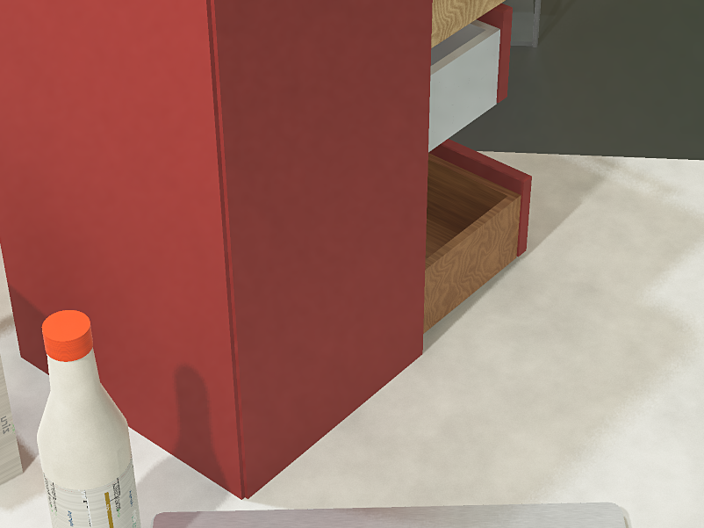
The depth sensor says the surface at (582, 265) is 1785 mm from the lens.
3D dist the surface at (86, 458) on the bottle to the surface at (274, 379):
221 mm
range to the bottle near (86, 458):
1301 mm
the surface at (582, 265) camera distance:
1785 mm
